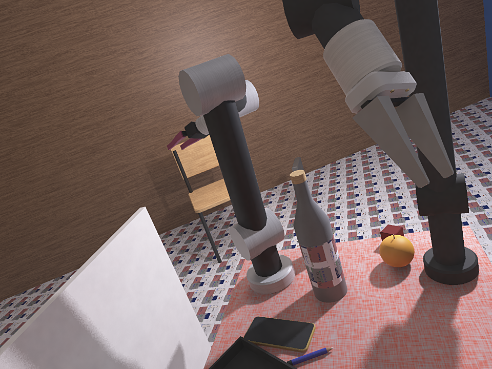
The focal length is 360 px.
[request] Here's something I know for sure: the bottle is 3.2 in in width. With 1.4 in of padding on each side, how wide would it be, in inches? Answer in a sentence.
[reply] It works out to 6 in.
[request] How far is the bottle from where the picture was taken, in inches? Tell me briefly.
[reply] Depth: 32.6 in.
